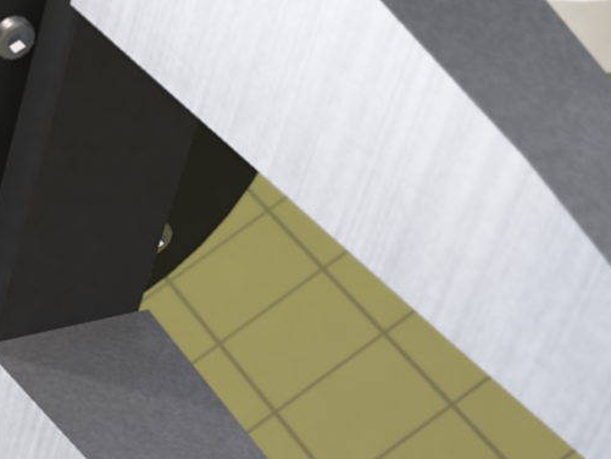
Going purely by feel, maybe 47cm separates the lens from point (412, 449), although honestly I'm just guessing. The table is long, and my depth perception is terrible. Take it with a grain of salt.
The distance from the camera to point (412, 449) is 49.3cm.
